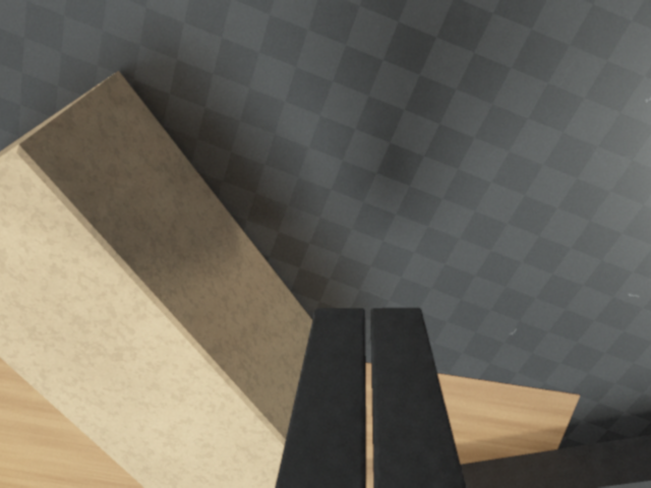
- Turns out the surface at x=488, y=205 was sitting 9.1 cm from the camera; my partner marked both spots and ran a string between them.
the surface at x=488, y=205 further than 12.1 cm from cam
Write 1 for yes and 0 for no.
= 0
